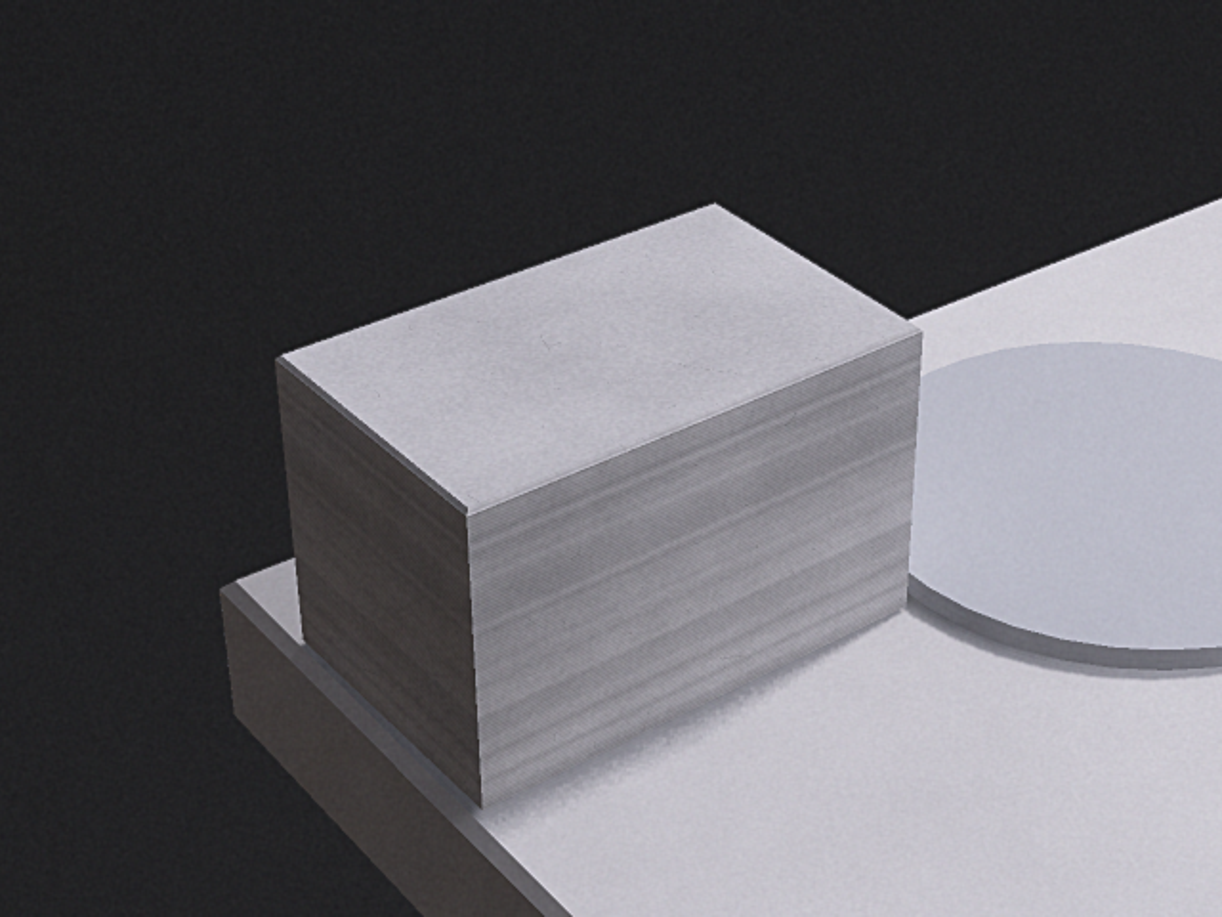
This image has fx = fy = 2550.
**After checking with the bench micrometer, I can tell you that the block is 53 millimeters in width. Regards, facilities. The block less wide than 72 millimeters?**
Yes

